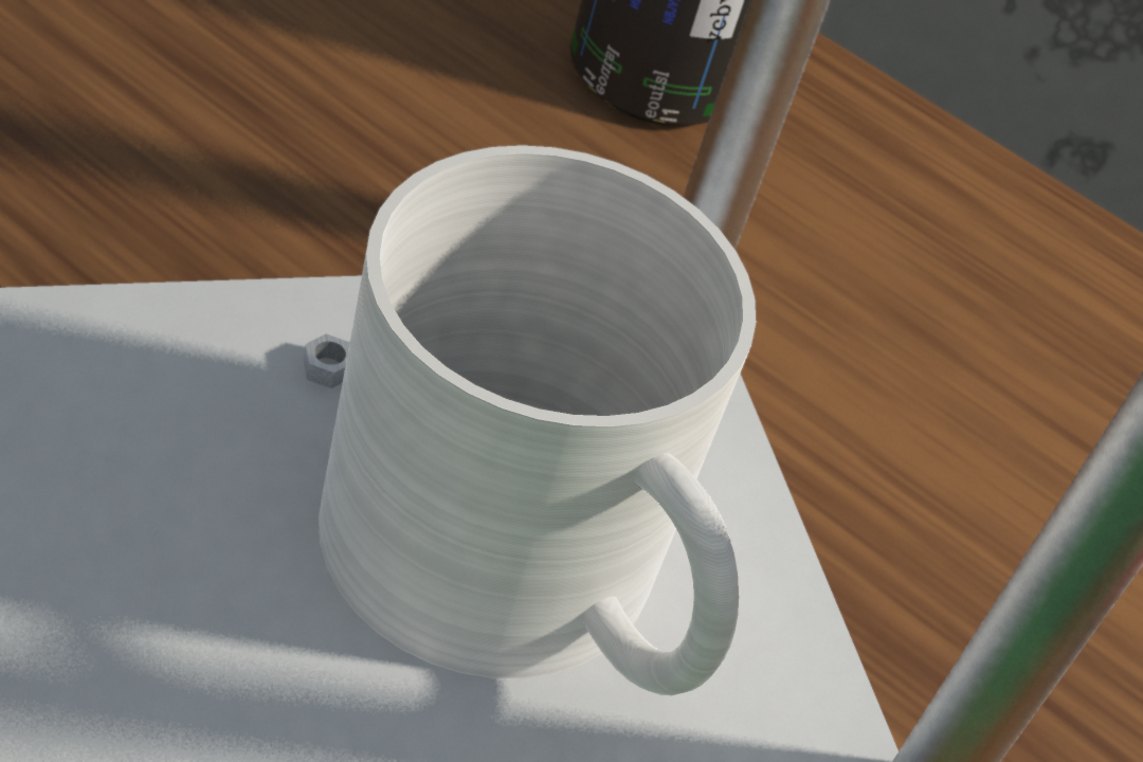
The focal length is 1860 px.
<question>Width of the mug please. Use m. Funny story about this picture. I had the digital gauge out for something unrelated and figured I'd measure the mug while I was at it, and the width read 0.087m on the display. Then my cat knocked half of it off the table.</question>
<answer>0.087m</answer>
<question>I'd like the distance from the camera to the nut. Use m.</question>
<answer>0.519m</answer>
